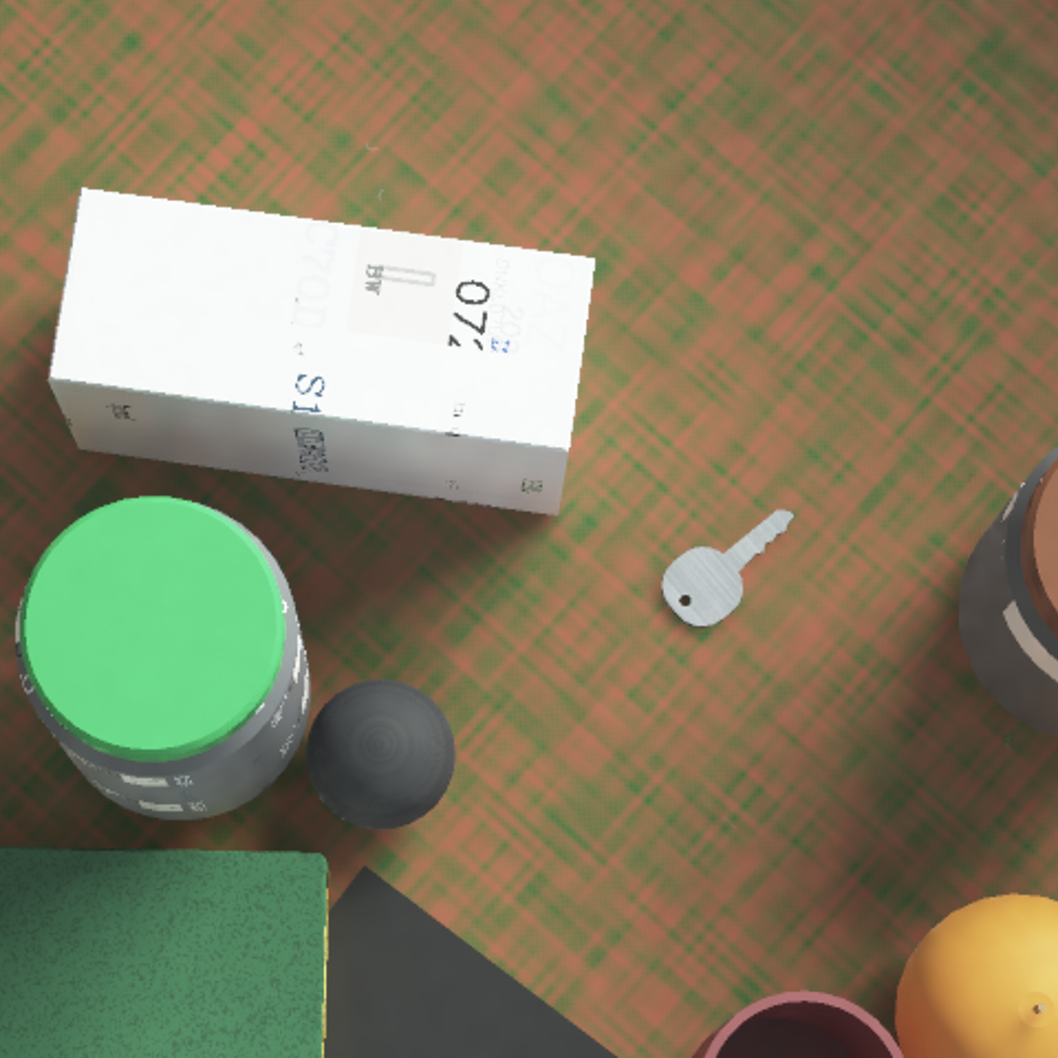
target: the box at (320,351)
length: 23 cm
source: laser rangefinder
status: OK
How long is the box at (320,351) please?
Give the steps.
True span ~ 23.0 cm (given)
No estimate is needed, so the answer is 23.0 cm.
